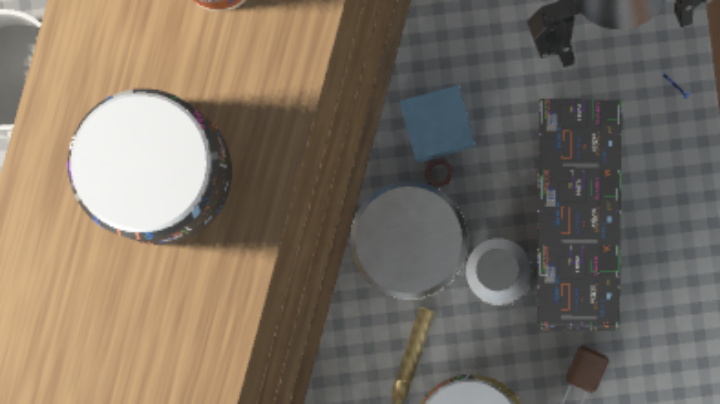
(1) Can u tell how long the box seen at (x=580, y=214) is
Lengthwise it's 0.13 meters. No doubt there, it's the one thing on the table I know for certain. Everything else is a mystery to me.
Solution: 0.13 meters.
